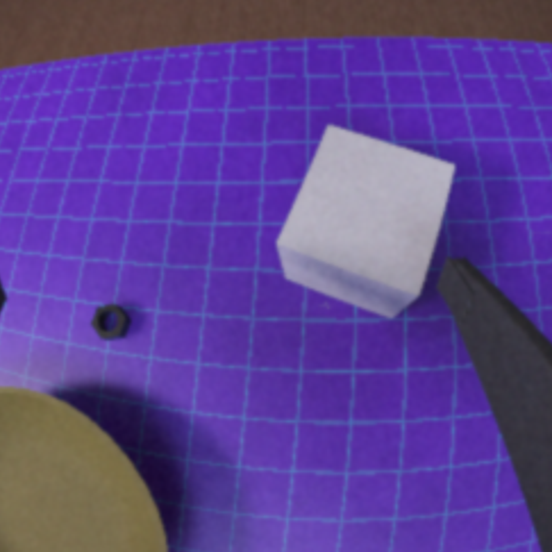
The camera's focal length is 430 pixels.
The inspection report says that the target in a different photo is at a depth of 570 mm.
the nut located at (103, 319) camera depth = 195 mm.
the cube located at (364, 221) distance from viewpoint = 145 mm.
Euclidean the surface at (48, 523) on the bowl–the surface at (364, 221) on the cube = 201 mm.
